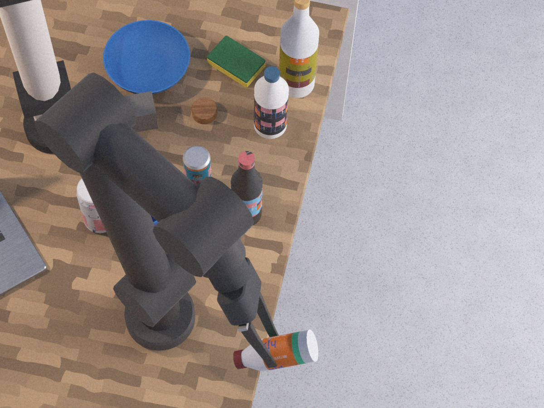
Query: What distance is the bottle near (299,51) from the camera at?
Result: About 8 feet
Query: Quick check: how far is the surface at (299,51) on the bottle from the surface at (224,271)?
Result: About 2.4 feet
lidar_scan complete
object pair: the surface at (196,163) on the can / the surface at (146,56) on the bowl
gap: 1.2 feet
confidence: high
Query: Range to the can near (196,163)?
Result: About 7.7 feet
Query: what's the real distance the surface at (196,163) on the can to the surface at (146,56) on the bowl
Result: 1.2 feet
